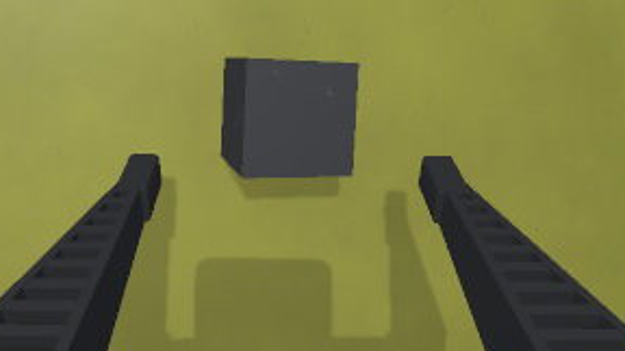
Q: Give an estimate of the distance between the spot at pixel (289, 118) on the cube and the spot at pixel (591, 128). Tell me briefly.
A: Looks like 19.2 cm.
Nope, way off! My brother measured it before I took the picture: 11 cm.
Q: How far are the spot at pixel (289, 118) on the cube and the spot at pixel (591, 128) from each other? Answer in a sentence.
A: It comes to 11 cm.
